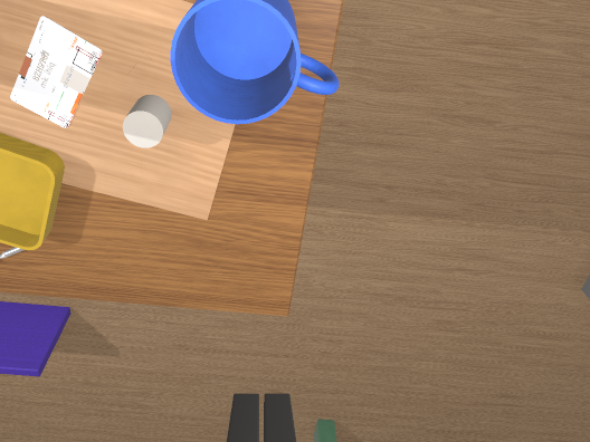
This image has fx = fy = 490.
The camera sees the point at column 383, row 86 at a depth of 1.252 m.
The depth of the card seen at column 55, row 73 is 0.411 m.
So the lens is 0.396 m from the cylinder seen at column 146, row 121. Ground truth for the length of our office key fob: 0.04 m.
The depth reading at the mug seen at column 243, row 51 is 0.401 m.
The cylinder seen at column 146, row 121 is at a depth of 0.396 m.
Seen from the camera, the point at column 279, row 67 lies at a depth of 0.401 m.
